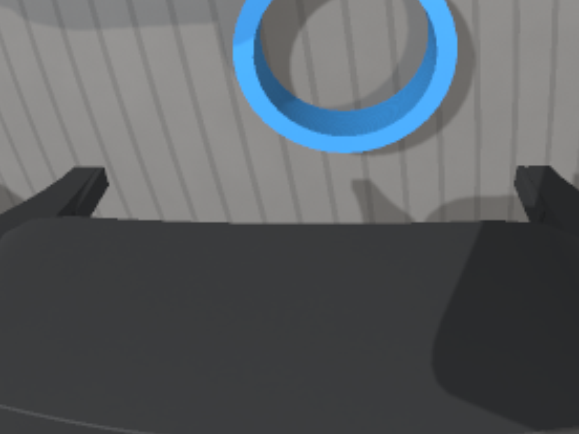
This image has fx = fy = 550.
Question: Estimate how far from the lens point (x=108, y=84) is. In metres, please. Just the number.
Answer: 0.258

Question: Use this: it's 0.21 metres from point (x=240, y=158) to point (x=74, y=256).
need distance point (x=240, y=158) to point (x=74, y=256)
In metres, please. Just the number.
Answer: 0.21

